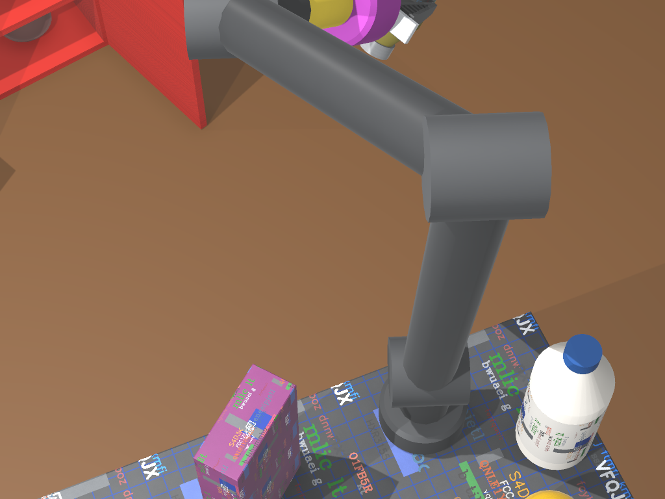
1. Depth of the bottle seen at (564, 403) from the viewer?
112.2 centimeters.
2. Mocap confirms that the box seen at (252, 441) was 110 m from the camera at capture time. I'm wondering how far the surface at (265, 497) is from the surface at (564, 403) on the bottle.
26.5 centimeters.
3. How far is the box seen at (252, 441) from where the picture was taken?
110 m can't be right. It looks like about 105.8 centimeters.
